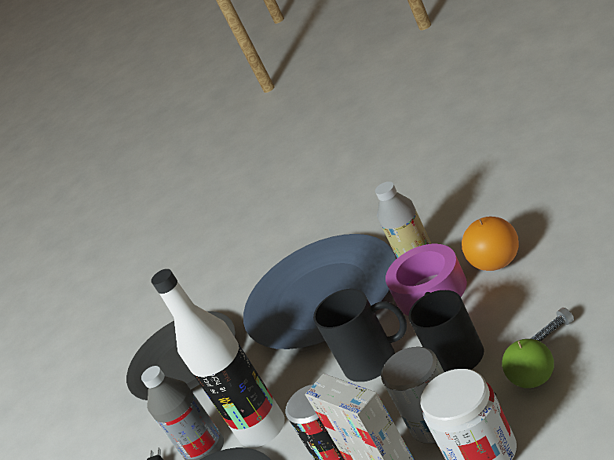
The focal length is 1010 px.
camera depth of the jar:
116.4 cm.
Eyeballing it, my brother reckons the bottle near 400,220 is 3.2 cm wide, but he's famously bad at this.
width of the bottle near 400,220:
5.7 cm.
